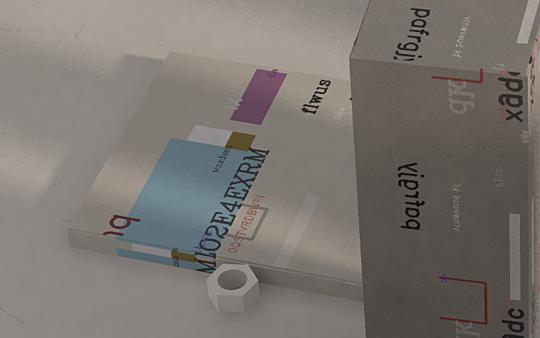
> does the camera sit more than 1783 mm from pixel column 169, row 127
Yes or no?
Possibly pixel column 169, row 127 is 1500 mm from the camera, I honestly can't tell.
no
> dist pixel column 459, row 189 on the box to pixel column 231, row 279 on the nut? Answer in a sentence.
The segment joining pixel column 459, row 189 on the box and pixel column 231, row 279 on the nut has a length of 202 mm.
